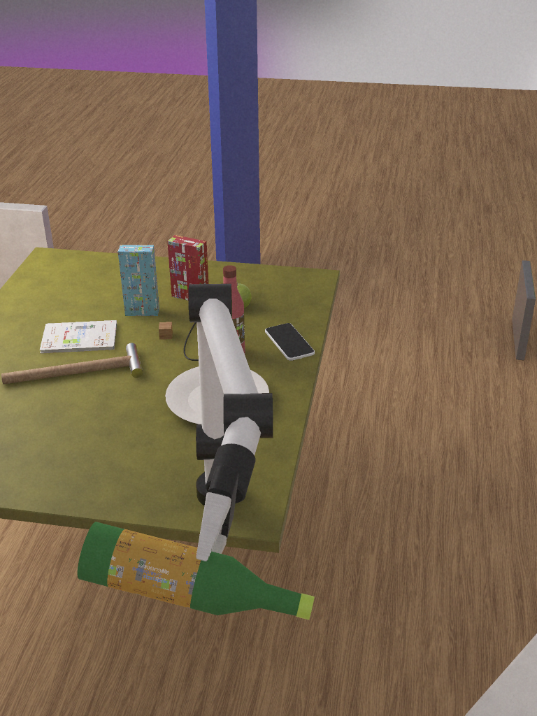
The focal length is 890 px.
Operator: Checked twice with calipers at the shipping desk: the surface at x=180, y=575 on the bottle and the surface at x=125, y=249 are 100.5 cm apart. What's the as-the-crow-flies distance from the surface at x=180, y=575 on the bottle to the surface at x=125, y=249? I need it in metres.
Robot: I'll go with the given 1.005m.
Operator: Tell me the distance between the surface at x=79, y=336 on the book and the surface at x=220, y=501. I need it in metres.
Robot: 0.932m
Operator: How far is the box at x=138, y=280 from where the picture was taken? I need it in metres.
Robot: That's 1.825m.
